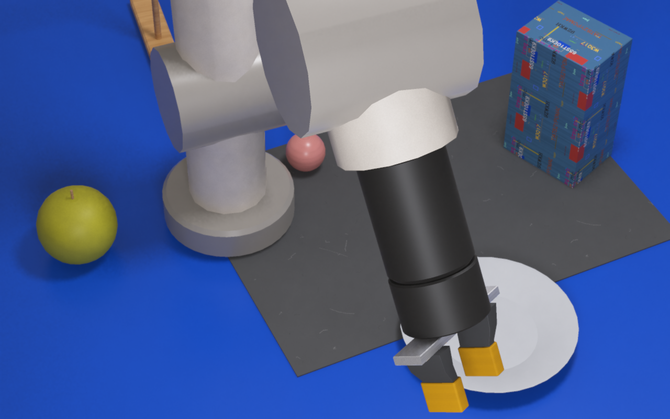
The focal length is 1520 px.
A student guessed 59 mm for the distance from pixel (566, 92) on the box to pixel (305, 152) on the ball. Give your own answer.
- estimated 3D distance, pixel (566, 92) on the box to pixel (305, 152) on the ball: 261 mm
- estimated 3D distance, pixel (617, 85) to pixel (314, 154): 302 mm
